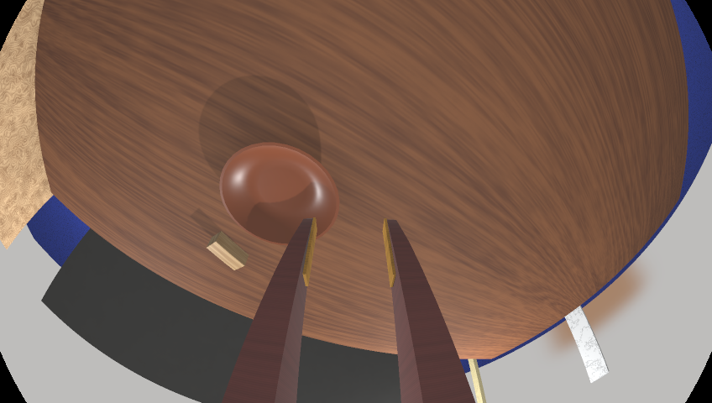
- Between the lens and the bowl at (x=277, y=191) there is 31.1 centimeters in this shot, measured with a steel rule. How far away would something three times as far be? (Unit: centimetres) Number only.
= 93.3
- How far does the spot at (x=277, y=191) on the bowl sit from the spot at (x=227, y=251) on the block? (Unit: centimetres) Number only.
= 15.1
